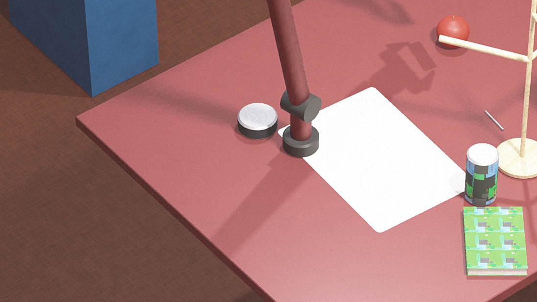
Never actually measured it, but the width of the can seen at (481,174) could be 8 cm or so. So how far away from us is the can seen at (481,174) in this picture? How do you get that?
Actual size ≈ 6.5 cm
Edge pixels: (465, 173), (497, 175)
Size in pixels = √((497 − 465)² + (175 − 173)²) = 32 px
Focal length ≈ 2430 px
Distance = focal length × actual size / size in pixels = 2430 × 6.5 / 32 = 493.6 cm
